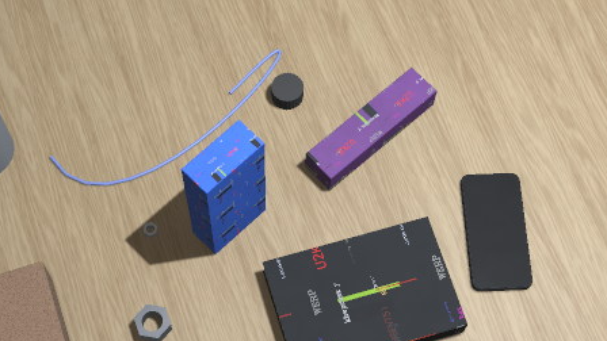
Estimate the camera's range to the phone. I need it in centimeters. It's 134 cm away.
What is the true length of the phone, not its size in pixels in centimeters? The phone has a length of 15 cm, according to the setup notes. 15 cm.
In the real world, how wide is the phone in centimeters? 7 cm wide.
